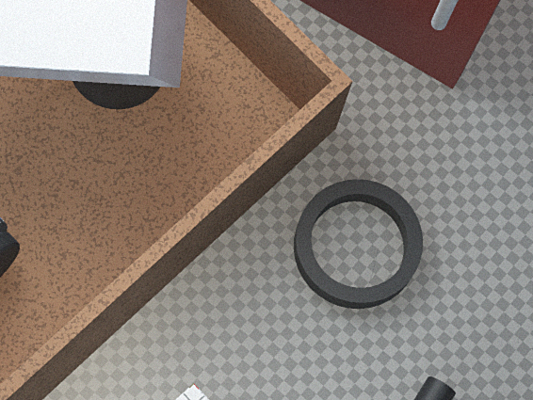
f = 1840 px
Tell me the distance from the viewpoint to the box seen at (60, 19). 1.31 m
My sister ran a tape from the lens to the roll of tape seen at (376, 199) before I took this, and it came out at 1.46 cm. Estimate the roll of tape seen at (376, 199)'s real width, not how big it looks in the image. 0.1 m
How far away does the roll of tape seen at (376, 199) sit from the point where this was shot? That 1.46 cm doesn't fit this picture. I'd estimate 1.46 m.
